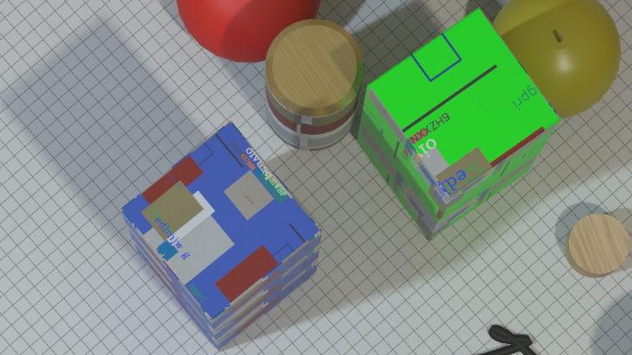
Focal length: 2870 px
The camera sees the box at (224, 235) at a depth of 1.44 meters.
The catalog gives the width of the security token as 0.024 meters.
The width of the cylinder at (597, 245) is 0.04 meters.
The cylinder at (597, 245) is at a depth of 1.62 meters.
